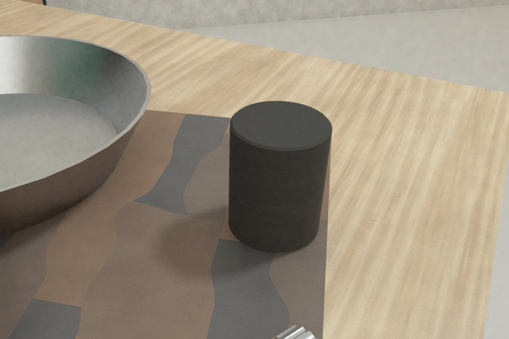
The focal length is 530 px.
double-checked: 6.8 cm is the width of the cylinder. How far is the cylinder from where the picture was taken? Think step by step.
Physical size = 6.8 cm, as given
Edges: (229, 175), (325, 178)
Size in pixels = sqrt((325 - 229)**2 + (178 - 175)**2) = 96 px
Depth = focal length * physical size / size in pixels = 530 * 6.8 / 96 = 37.5 cm
